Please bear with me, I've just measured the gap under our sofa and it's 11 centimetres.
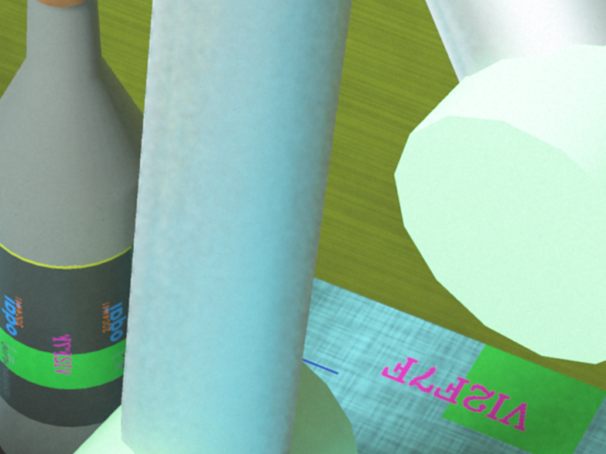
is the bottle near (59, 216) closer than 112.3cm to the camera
No.
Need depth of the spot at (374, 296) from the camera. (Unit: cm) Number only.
222
